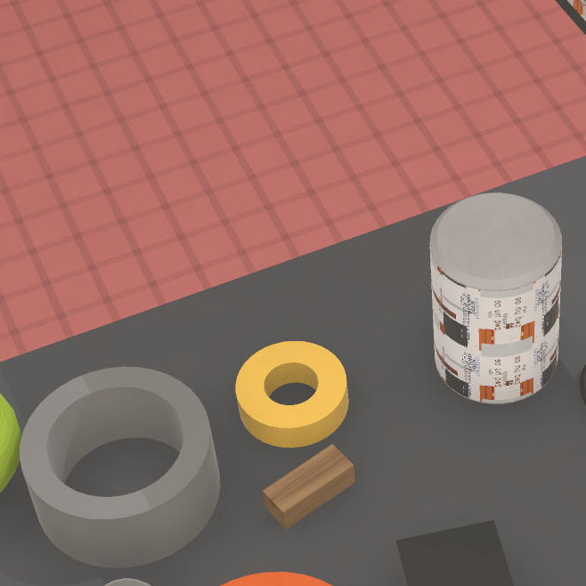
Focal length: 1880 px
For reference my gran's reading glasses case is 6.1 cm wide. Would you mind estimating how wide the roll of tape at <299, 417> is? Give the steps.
Distance ~ 109.6 cm
Edges: (236, 400), (346, 388)
Size in the image = sqrt((346 - 236)**2 + (400 - 388)**2) = 111 px
Physical size = distance * size in the image / focal length = 109.6 * 111 / 1880 = 6.5 cm
